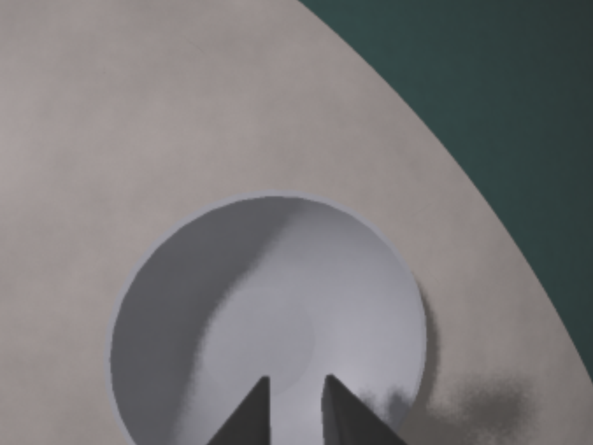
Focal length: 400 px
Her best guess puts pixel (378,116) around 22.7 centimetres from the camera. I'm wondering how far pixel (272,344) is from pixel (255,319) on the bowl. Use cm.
1.8 cm.
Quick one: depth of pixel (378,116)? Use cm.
25.1 cm.
